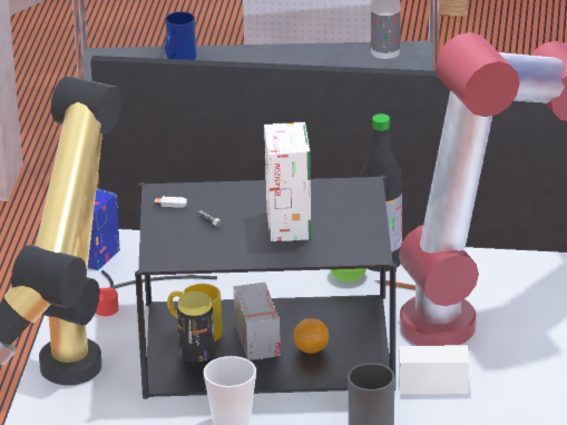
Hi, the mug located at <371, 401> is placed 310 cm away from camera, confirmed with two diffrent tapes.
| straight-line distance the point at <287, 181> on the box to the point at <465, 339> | 35 cm. |
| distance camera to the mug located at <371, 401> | 310 cm. |
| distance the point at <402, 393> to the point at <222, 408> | 24 cm. |
